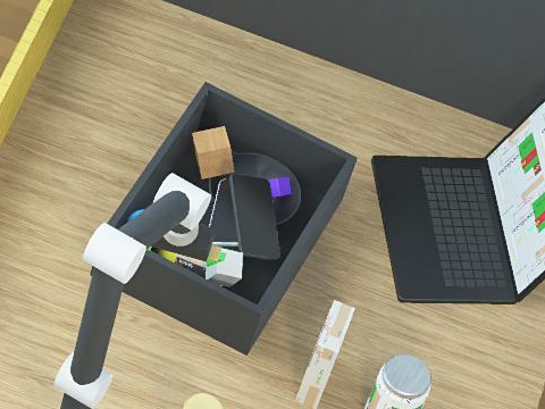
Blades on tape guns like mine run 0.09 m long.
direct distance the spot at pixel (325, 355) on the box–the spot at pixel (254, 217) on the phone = 0.32 m.
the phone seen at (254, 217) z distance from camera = 4.43 m.
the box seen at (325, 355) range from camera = 4.23 m.
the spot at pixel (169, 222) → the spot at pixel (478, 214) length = 0.9 m.
